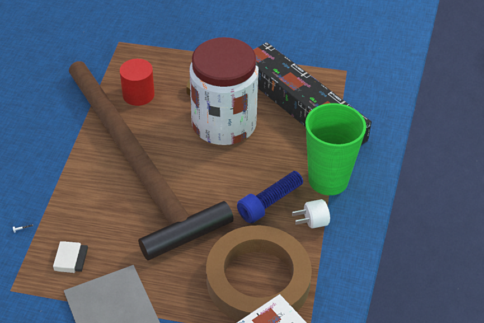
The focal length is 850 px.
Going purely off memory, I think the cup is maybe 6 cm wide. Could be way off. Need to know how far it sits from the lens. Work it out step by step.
Real size ≈ 6.0 cm
Opposite edges: (307, 140), (356, 157)
Size in the image = √((356 − 307)² + (157 − 140)²) = 52 px
Distance from the camera = focal length × real size ÷ size in the image = 850 × 6.0 ÷ 52 = 98.1 cm
